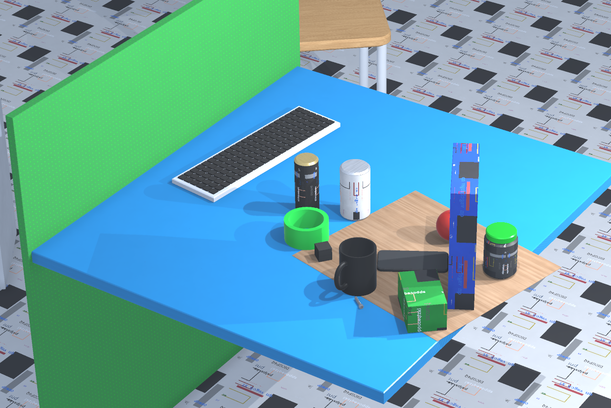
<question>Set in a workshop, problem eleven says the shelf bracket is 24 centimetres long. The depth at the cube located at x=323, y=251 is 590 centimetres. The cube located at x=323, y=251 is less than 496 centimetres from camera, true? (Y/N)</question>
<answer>N</answer>
